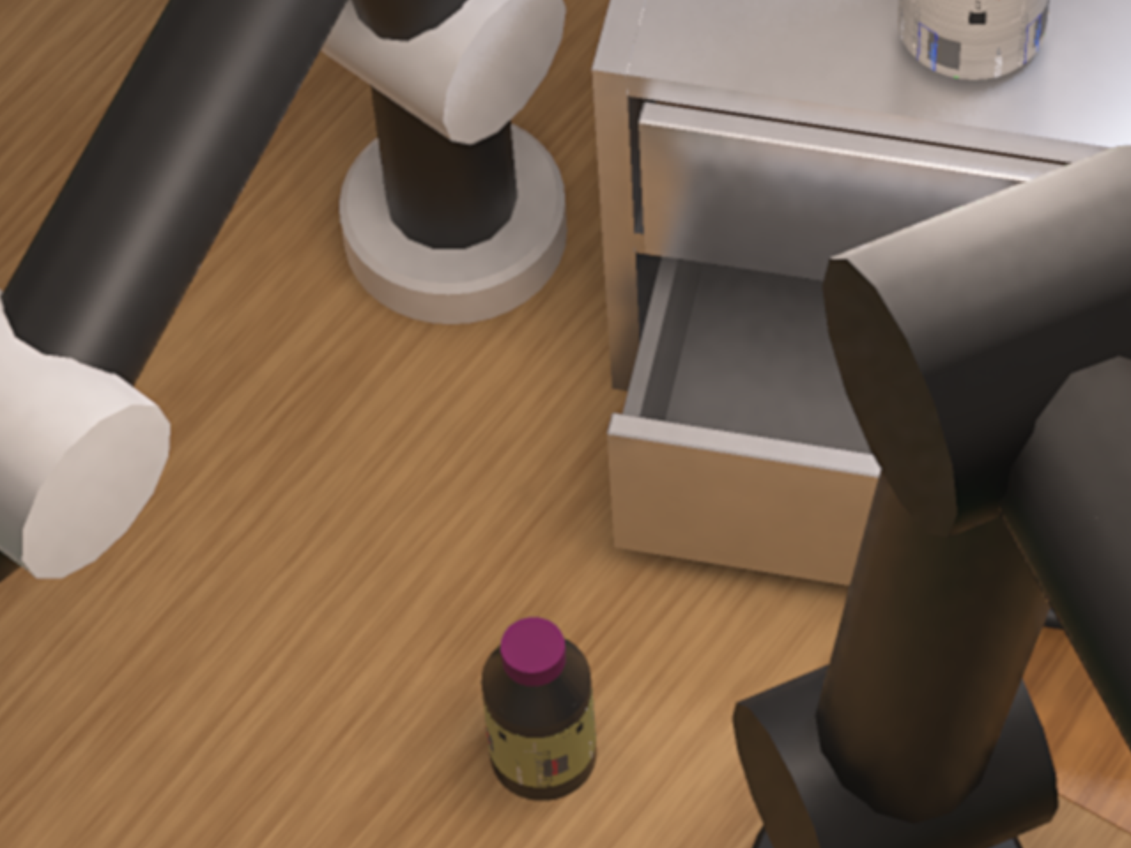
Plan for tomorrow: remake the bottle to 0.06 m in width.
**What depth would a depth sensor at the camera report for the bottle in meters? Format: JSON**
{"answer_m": 1.94}

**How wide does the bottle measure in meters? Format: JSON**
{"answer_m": 0.05}

